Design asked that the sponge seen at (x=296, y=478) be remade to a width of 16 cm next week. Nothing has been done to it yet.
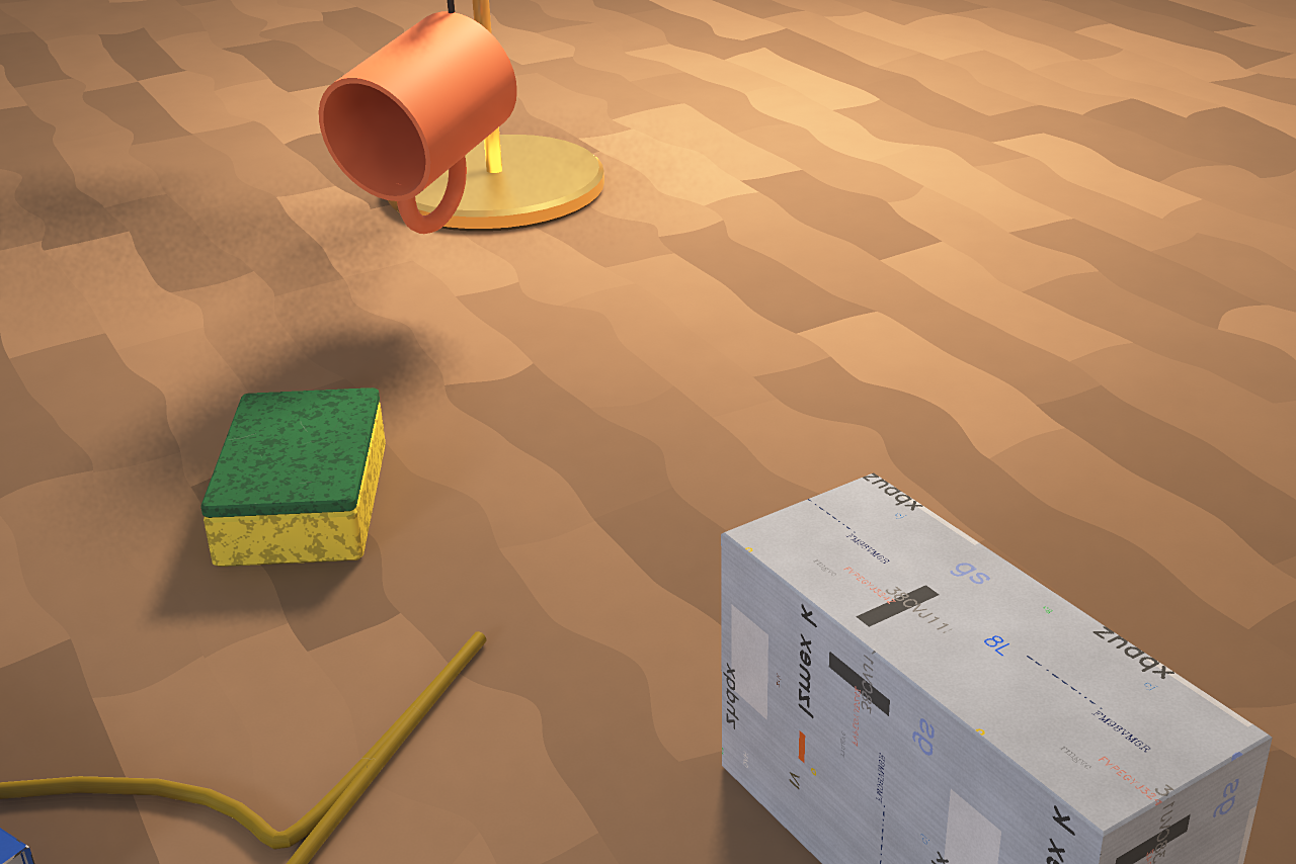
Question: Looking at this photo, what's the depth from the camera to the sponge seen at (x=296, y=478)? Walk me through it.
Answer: Real size ≈ 7.5 cm
Edge pixels: (209, 481), (378, 473)
Size in the image = √((378 − 209)² + (481 − 473)²) = 169 px
Focal length ≈ 1570 px
Distance = focal length × real size ÷ size in the image = 1570 × 7.5 ÷ 169 = 69.7 cm
